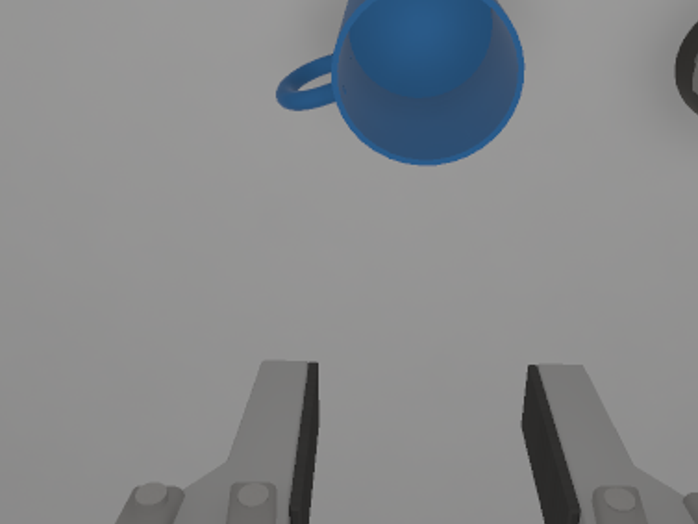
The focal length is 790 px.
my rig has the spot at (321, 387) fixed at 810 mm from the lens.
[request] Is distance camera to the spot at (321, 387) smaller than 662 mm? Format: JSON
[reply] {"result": false}
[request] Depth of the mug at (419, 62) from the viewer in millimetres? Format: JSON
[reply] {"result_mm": 639}
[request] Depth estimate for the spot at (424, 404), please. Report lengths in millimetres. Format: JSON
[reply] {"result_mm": 814}
